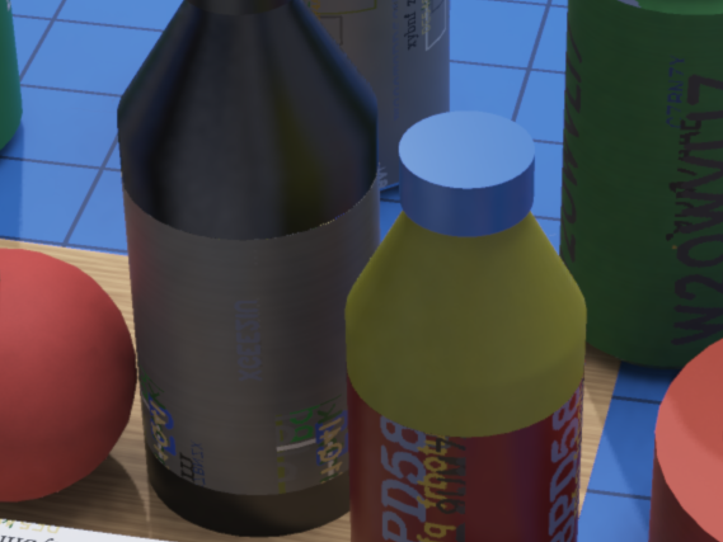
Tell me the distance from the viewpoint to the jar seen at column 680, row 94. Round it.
72 cm
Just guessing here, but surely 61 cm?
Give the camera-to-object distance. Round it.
72 cm
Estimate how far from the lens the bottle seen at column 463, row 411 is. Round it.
63 cm
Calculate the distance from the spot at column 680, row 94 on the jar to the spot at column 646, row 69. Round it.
1 cm
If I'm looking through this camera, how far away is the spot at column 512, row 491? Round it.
64 cm
